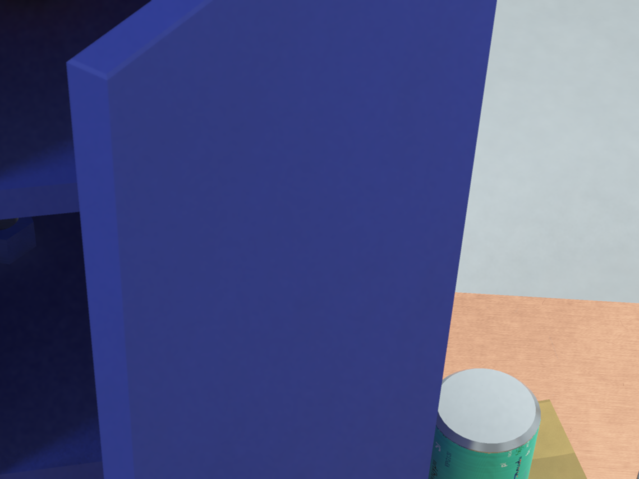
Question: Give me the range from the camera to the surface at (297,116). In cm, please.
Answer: 49.9

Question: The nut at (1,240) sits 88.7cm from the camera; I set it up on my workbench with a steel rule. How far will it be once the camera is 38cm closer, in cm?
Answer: 50.7

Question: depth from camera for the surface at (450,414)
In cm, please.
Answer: 96.1

